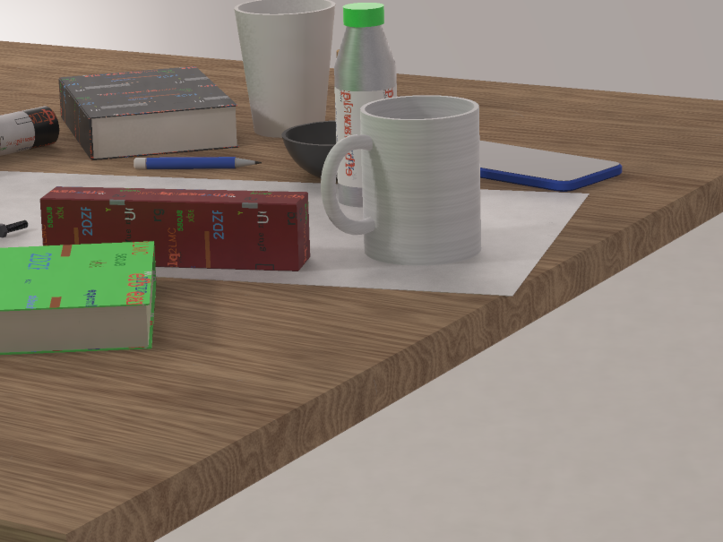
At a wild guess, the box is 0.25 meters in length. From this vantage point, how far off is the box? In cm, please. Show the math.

Real size ≈ 18.5 cm
Opposite edges: (41, 225), (308, 231)
Apparent size = √((308 − 41)² + (231 − 225)²) = 267 px
Focal length ≈ 2380 px
Depth = focal length × real size / apparent size = 2380 × 18.5 / 267 = 164.9 cm
